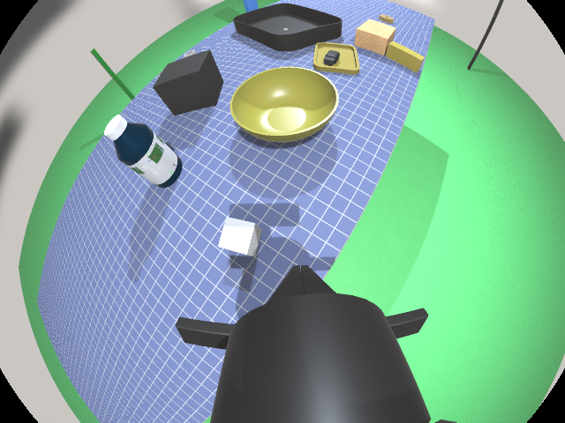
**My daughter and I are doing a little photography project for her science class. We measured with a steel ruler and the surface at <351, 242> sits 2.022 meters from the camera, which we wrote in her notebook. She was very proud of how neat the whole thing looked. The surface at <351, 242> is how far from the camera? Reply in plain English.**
Based on your figure, 2.022 meters.

